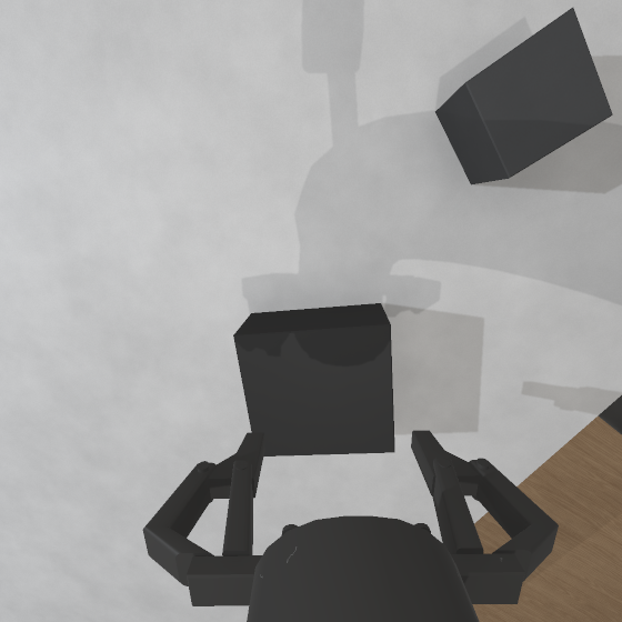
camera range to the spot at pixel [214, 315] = 256 mm
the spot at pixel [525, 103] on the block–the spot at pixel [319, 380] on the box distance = 183 mm
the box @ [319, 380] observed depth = 212 mm
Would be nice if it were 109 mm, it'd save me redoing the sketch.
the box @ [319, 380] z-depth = 212 mm
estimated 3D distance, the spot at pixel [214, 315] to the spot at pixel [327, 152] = 144 mm
